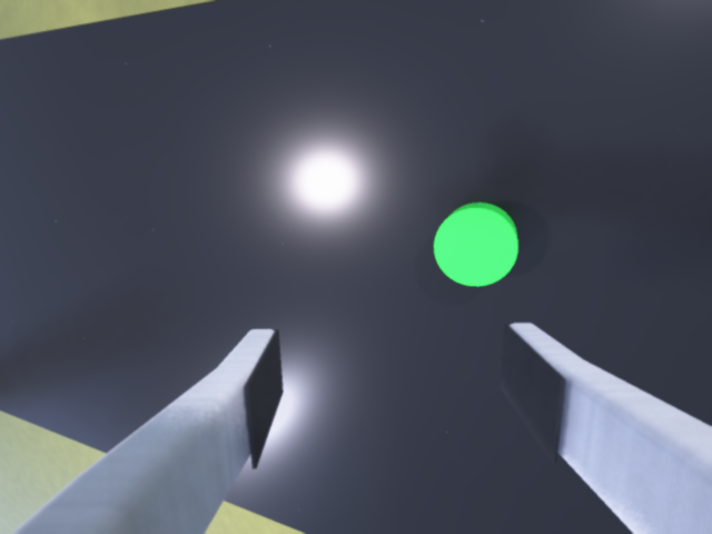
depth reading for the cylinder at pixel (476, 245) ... 25 cm
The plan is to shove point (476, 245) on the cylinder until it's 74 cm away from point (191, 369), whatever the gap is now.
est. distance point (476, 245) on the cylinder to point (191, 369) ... 36 cm
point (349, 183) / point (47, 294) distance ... 47 cm
